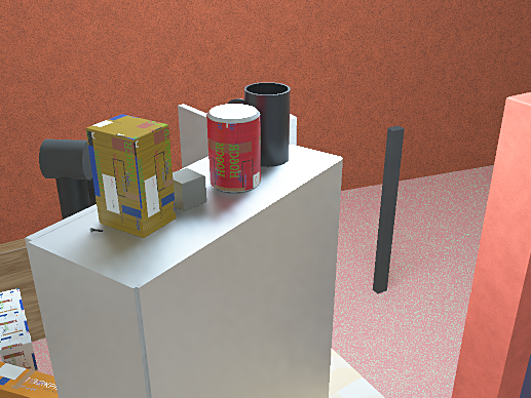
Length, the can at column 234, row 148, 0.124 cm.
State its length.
That 0.124 cm doesn't fit this picture. I'd estimate 0.124 m.
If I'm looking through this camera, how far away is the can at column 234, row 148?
0.882 m
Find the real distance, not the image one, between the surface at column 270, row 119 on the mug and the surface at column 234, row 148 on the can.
0.113 m
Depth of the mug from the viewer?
0.968 m
